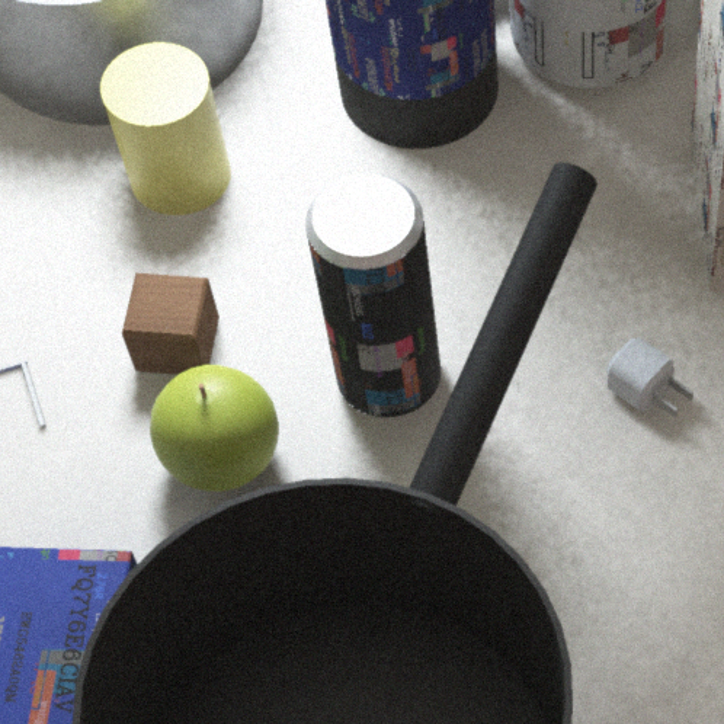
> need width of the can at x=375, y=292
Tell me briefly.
The width of the can at x=375, y=292 is 0.051 m.
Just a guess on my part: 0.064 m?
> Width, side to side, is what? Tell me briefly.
Edge to edge, the can at x=375, y=292 spans 0.051 m.
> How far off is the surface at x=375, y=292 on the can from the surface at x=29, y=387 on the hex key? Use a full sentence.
Between the surface at x=29, y=387 on the hex key and the surface at x=375, y=292 on the can, the distance is 0.215 m.
